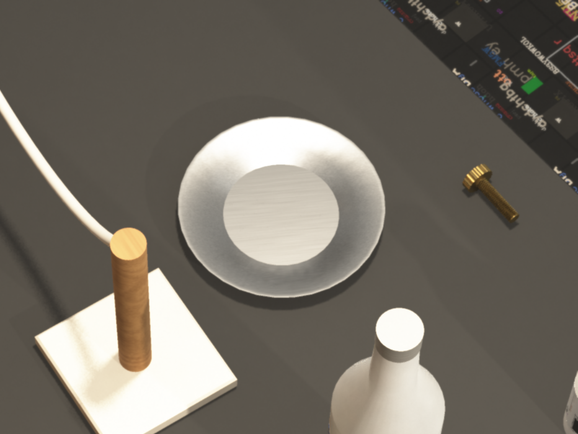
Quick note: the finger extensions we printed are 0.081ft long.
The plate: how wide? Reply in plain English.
My estimate is 0.5ft.
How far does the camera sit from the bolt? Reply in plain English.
Roughly 6.3ft from the viewpoint.
